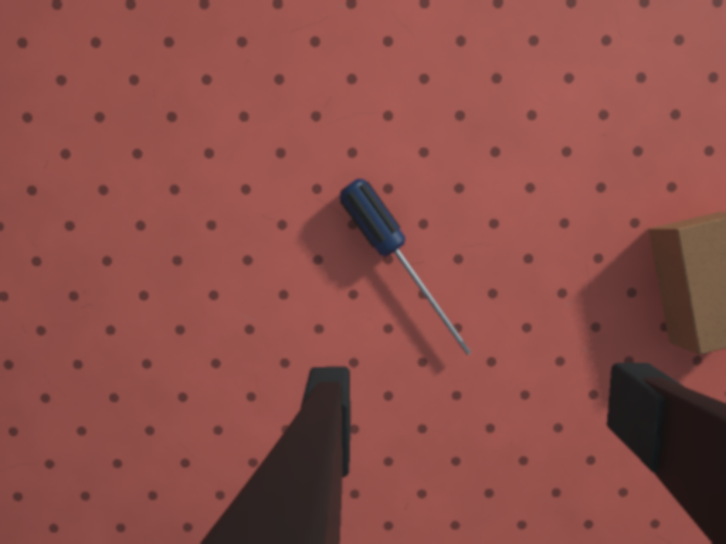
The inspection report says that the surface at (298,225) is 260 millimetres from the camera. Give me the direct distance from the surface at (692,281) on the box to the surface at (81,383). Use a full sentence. The vector from the surface at (692,281) on the box to the surface at (81,383) has a length of 303 millimetres.
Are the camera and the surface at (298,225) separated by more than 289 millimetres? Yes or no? no
